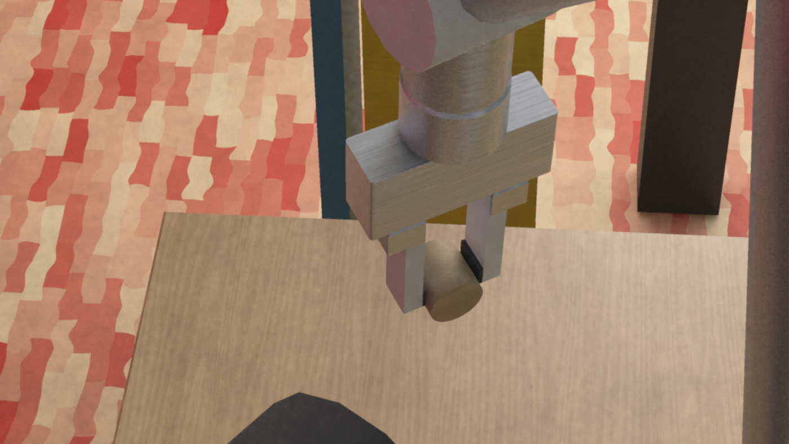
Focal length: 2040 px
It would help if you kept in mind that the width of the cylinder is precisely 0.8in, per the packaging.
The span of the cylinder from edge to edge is 0.8in.
